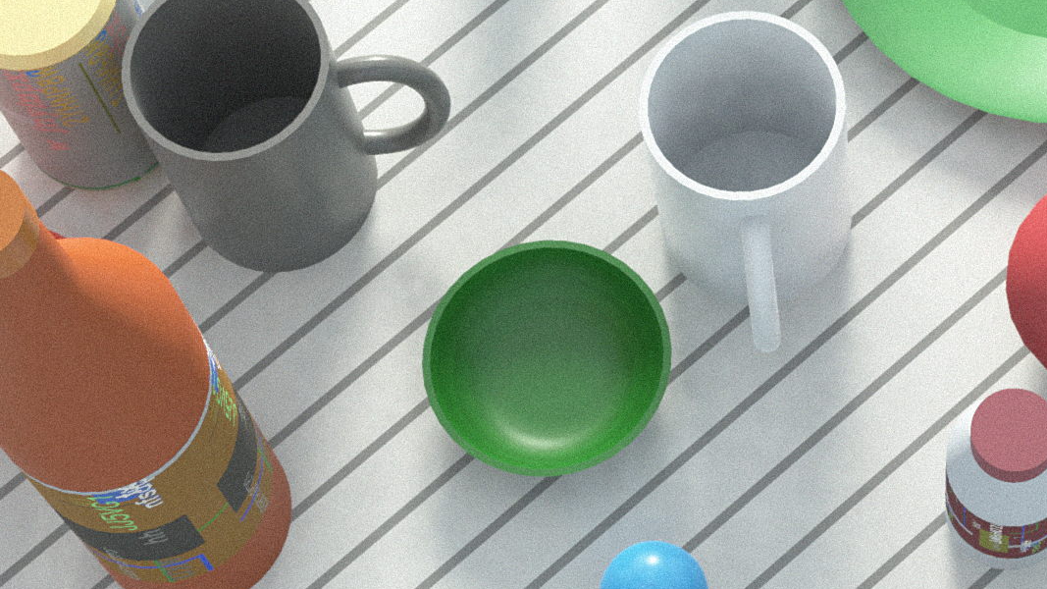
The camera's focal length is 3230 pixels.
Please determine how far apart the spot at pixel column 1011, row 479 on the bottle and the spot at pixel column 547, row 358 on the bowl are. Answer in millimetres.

203 millimetres.

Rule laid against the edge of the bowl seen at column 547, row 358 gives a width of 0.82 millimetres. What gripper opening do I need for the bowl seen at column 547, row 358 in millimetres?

That 0.82 millimetres doesn't fit this picture. I'd estimate 93 millimetres.

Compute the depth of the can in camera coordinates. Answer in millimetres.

1157 millimetres.

